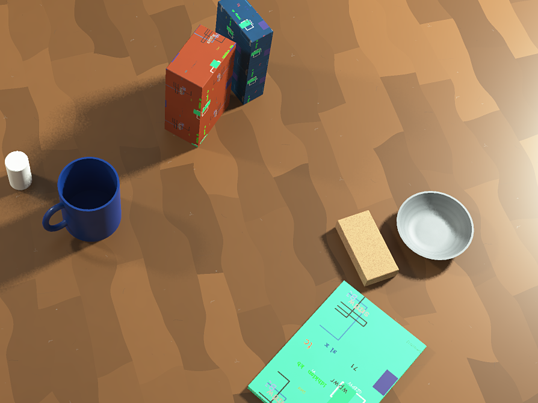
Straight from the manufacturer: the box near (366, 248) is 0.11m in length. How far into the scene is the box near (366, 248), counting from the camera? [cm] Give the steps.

Physical size ~ 11.0 cm (from the question)
Opposite edges: (350, 216), (382, 280)
Apparent size = sqrt((382 - 350)**2 + (280 - 216)**2) = 72 px
Focal length ~ 1070 px
Depth = focal length * physical size / apparent size = 1070 * 11.0 / 72 = 163.5 cm
